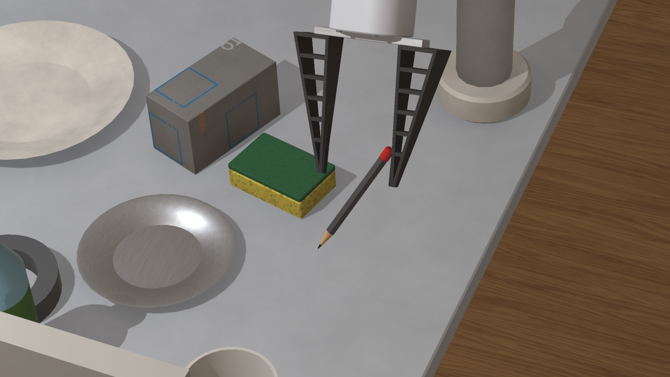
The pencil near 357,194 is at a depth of 4.2ft.
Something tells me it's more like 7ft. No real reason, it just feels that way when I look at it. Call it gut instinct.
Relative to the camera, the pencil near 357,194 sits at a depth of 4.2ft.
